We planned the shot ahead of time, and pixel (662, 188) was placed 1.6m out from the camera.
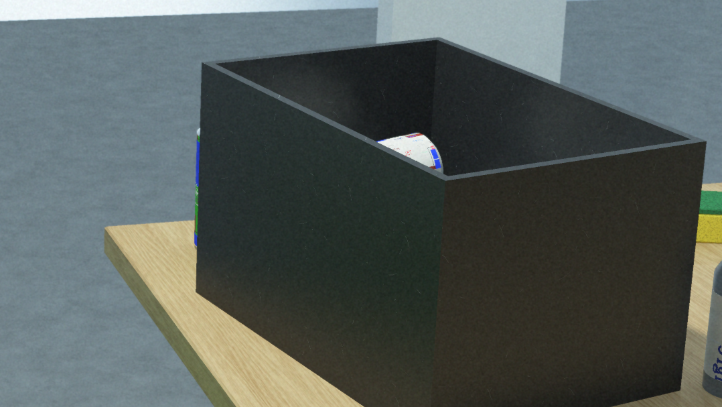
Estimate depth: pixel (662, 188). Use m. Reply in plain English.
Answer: Pixel (662, 188) sits 1.6m from the camera.
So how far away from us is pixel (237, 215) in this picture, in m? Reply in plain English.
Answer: The distance from the camera to pixel (237, 215) is 1.75m.
